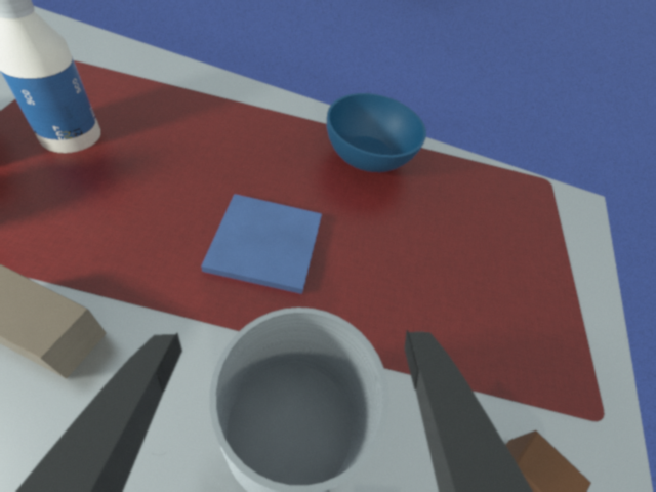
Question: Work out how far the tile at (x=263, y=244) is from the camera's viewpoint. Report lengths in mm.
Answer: 339

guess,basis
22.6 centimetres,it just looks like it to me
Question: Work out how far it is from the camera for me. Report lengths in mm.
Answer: 339

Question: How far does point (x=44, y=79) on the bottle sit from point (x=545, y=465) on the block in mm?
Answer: 469

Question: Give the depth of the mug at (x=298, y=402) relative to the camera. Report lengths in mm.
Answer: 270

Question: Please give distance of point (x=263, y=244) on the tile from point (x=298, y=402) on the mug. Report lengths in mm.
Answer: 135

